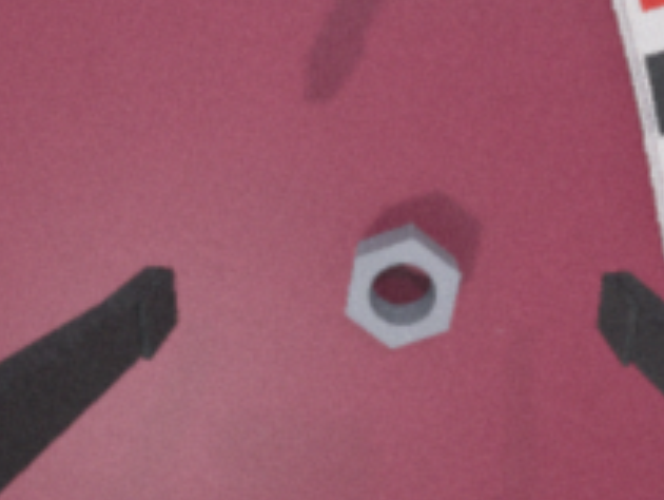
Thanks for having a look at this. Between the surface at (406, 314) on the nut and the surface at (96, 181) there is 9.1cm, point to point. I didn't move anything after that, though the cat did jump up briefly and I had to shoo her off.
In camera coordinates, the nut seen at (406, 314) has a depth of 17.1cm.
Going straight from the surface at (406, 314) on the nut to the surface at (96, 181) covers 9.1cm.
